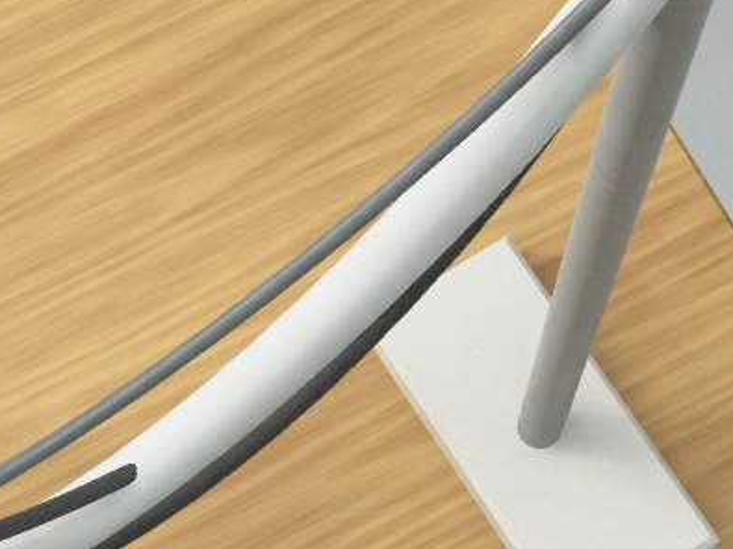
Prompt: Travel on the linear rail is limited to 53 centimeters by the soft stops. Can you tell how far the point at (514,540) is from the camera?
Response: About 63 centimeters.

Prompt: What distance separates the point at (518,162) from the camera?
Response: About 39 centimeters.

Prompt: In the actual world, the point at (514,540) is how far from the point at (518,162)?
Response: About 25 centimeters.

